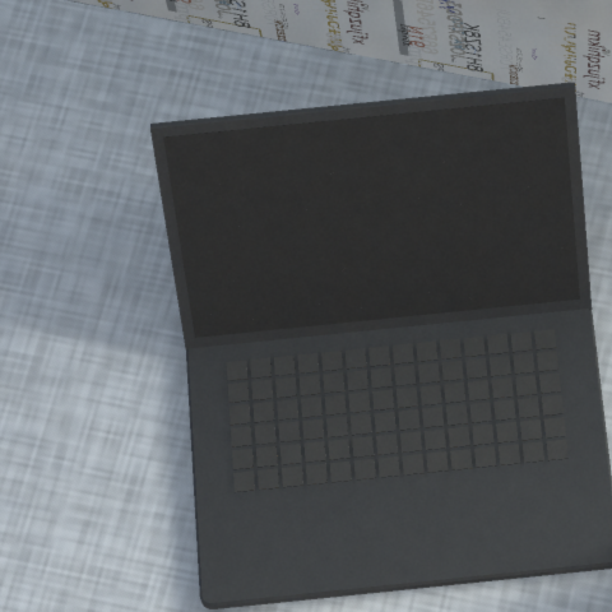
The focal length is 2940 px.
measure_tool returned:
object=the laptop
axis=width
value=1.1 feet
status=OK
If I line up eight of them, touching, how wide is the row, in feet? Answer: 8.8
